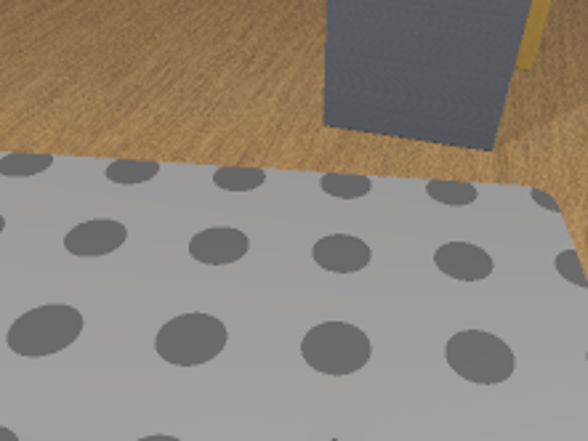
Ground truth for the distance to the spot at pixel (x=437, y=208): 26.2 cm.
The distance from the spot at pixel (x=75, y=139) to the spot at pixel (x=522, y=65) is 145.3 cm.
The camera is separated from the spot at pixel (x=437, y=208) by 26.2 cm.
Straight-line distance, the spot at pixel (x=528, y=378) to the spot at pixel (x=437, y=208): 9.7 cm.
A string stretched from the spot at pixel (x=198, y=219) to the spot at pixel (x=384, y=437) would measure 12.9 cm.
